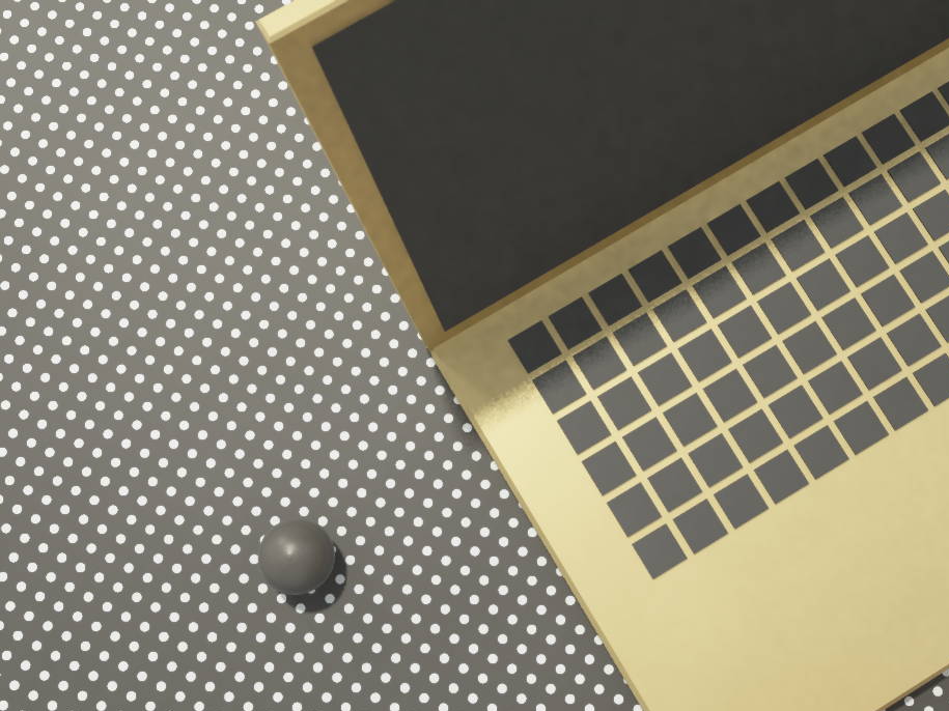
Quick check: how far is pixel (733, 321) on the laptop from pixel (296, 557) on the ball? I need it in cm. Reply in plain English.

That's roughly 19.5 cm.

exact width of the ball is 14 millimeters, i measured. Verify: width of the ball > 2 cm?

No.

